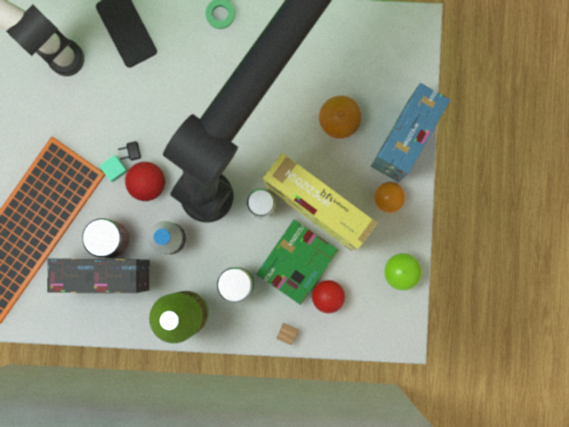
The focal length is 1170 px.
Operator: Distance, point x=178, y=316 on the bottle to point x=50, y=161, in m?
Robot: Roughly 0.49 m.
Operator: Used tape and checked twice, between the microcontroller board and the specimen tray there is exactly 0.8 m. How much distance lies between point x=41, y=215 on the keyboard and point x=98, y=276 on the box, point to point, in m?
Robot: Roughly 0.25 m.
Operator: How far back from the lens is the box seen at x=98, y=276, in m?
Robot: Roughly 2.11 m.
